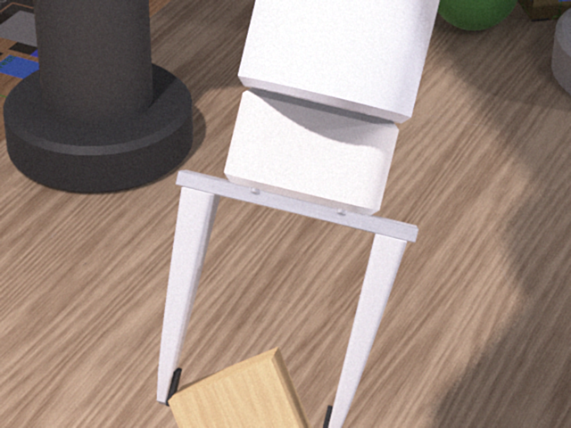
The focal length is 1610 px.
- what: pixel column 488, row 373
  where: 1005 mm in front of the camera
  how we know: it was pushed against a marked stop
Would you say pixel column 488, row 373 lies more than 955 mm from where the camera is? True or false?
true
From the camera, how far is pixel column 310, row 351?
about 1020 mm
